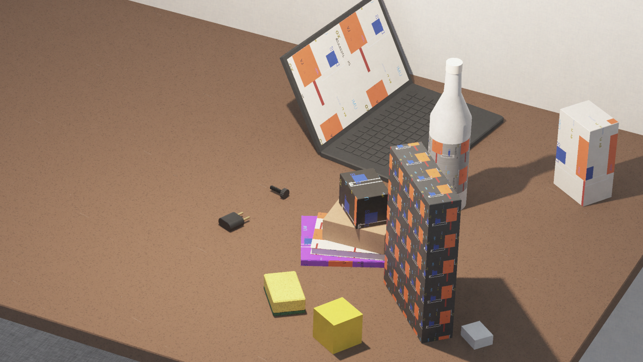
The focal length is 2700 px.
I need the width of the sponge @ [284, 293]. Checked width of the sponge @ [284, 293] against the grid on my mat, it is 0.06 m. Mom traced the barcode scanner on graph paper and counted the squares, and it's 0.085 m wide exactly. The stated value is 0.06 m.
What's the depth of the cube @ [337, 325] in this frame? The depth is 4.29 m.
